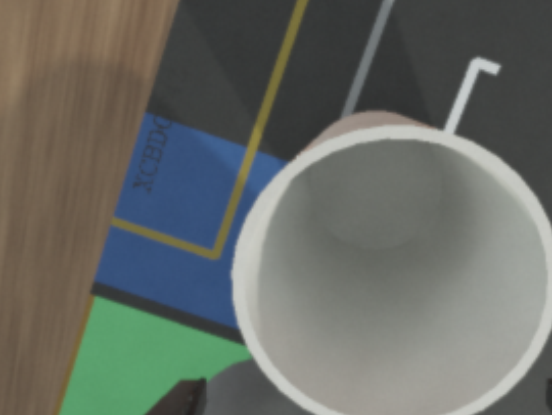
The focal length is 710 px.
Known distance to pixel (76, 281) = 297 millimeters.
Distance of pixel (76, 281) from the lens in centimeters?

29.7 cm

